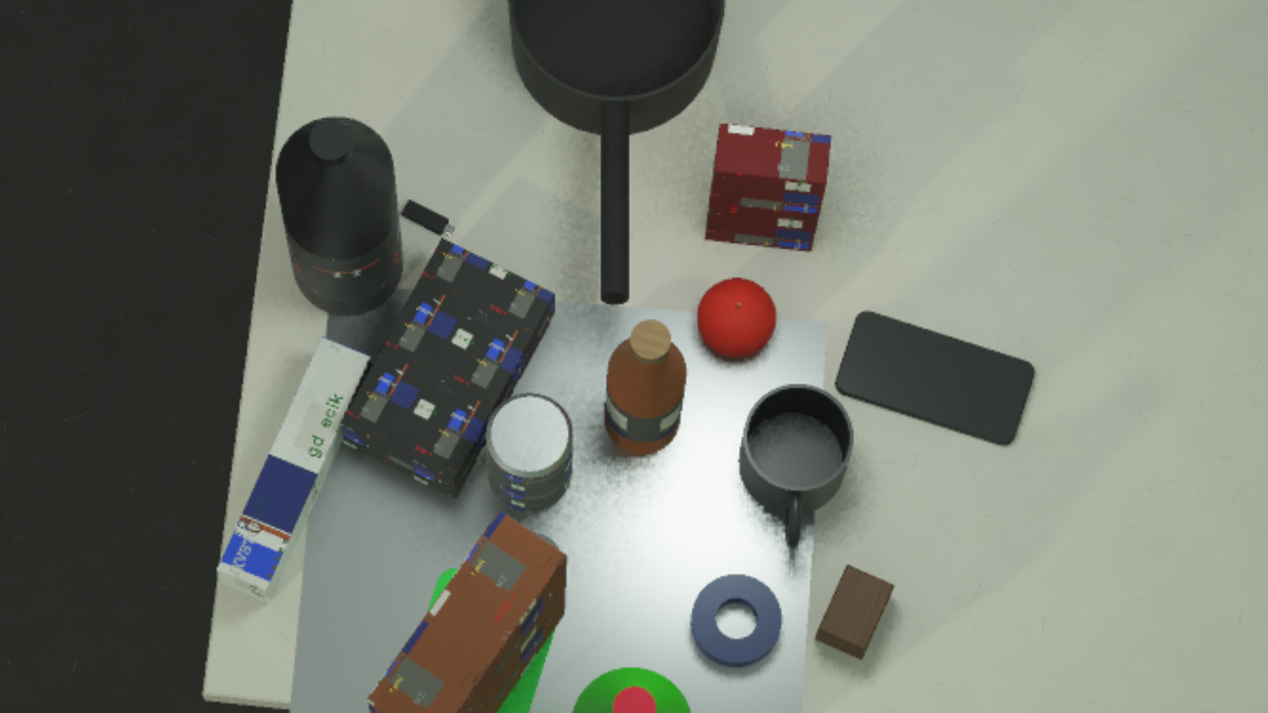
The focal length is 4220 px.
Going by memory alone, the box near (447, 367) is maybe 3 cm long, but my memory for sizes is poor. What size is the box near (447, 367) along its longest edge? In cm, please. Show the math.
Distance from the camera ≈ 326.3 cm
Endpoints: (395, 467), (501, 268)
Size in pixels = √((501 − 395)² + (467 − 268)²) = 225 px
Actual size = distance from the camera × size in pixels / focal length = 326.3 × 225 / 4220 = 17.4 cm
